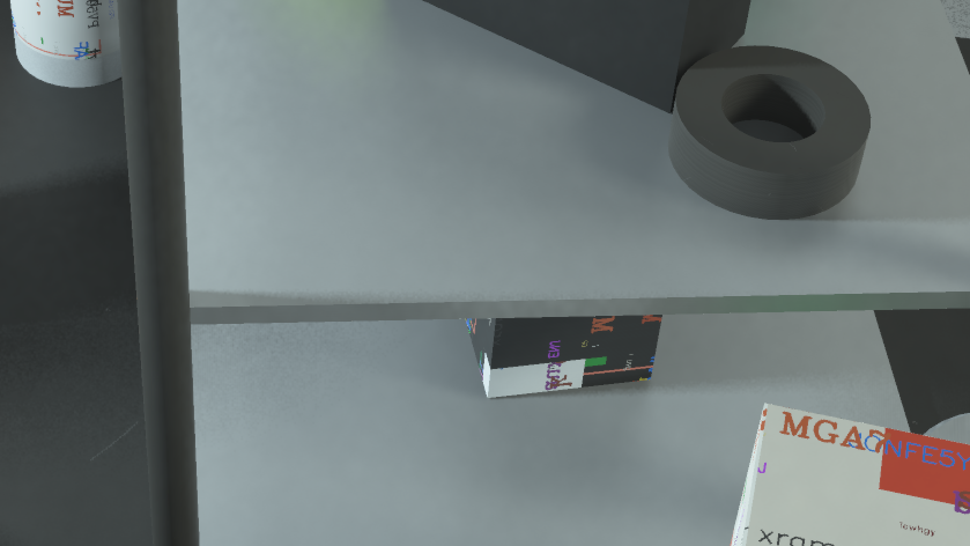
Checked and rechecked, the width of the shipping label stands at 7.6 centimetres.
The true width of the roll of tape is 5.8 centimetres.
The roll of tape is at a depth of 64.5 centimetres.
